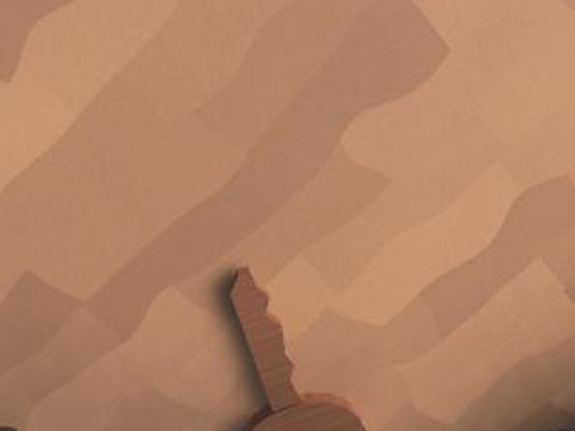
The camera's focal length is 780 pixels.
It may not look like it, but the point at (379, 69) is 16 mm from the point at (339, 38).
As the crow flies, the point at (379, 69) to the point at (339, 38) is 16 mm.
